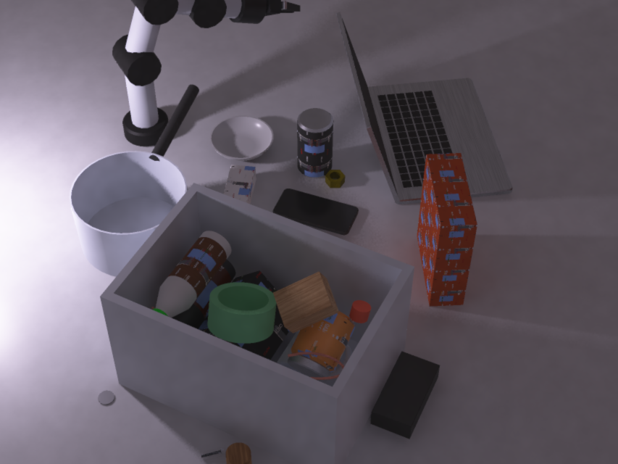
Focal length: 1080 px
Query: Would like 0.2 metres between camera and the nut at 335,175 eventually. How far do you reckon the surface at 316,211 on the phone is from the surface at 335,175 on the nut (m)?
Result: 0.1 metres.
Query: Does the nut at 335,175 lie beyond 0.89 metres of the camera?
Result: Yes.
